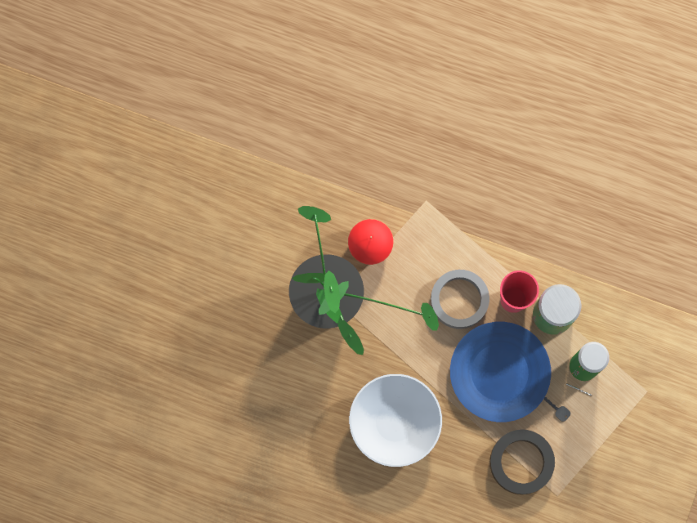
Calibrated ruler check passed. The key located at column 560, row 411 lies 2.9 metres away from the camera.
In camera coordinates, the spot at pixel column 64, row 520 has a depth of 2.9 metres.
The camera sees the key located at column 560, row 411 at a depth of 2.9 metres.
